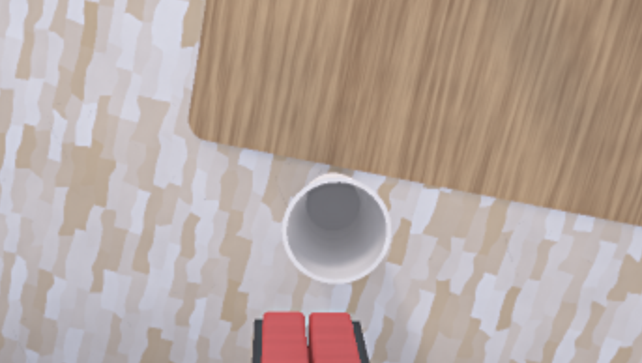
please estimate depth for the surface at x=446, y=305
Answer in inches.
About 21.4 inches.
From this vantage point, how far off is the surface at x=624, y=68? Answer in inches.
About 20.4 inches.
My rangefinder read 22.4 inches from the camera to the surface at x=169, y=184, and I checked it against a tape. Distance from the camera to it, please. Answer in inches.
22.4 inches.
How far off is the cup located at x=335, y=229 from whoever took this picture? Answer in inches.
About 22.4 inches.
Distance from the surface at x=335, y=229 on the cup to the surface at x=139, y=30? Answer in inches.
About 9.3 inches.
